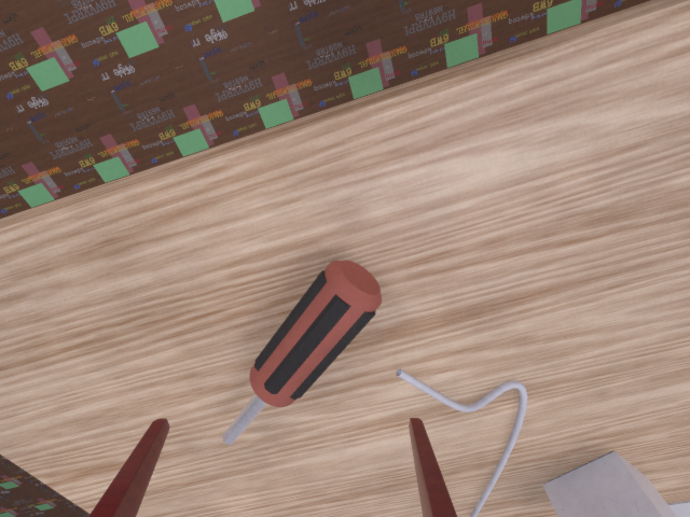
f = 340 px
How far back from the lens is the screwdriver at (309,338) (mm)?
about 117 mm
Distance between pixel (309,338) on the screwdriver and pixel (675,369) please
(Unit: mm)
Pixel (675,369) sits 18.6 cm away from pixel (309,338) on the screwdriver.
186 mm
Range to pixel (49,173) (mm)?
about 782 mm
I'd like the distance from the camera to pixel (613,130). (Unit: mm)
about 109 mm
